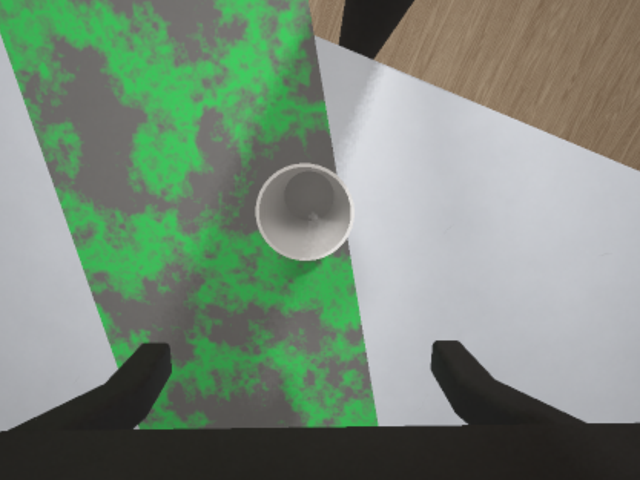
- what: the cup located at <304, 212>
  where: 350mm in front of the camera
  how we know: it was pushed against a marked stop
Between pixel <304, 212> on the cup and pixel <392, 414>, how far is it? 220mm
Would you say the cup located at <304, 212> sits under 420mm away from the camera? yes
